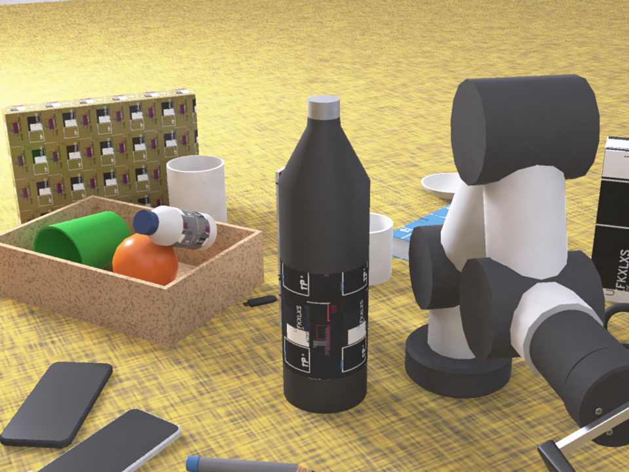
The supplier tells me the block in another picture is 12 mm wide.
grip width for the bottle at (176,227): 46 mm
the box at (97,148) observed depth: 1292 mm
